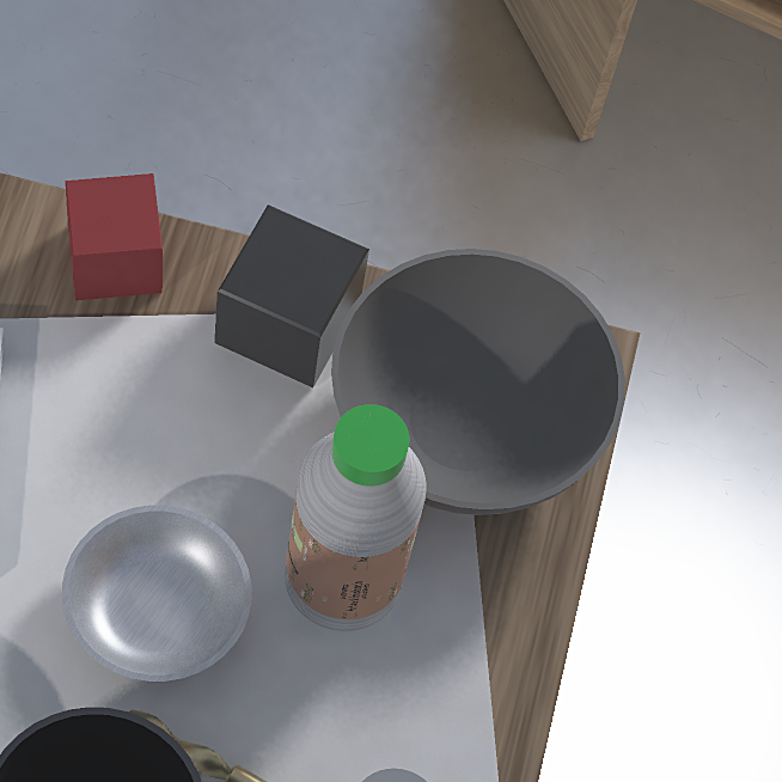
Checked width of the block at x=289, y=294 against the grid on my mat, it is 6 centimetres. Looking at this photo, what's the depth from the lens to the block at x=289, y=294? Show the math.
Physical span = 6.0 cm (as stated)
Edges: (231, 268), (343, 319)
Span in pixels = √((343 - 231)² + (319 - 268)²) = 123 px
Focal length ≈ 2250 px
Distance = focal length × physical span / span in pixels = 2250 × 6.0 / 123 = 109.8 cm
